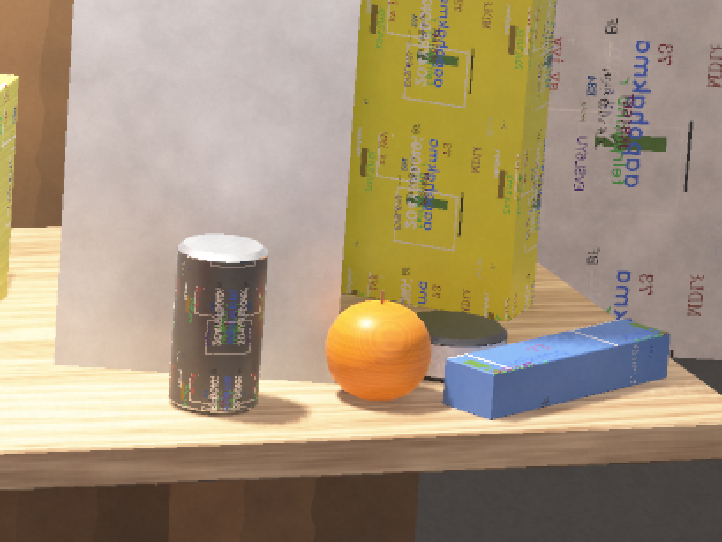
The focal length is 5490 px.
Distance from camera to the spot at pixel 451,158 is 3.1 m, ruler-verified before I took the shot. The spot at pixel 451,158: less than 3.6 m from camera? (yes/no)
Yes
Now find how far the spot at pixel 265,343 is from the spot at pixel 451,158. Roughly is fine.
0.2 m
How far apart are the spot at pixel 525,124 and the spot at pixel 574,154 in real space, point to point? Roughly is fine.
1.8 m
